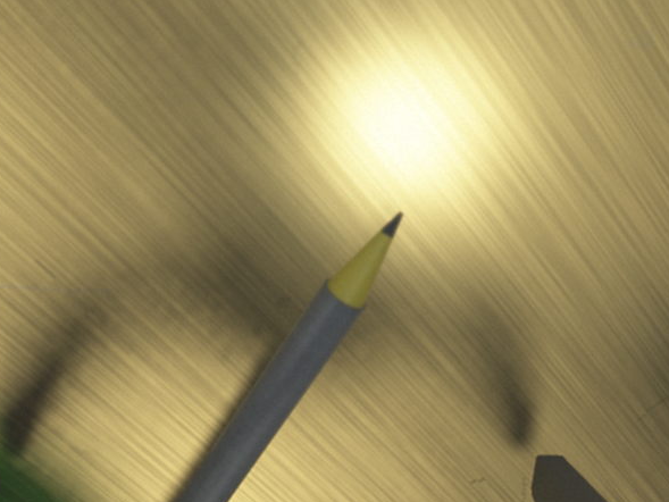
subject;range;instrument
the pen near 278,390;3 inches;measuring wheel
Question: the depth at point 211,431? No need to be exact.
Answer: The camera is 3 inches from point 211,431.

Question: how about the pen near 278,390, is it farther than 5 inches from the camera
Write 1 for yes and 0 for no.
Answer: 0

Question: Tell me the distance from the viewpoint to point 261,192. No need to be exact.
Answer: It's 3 inches away.

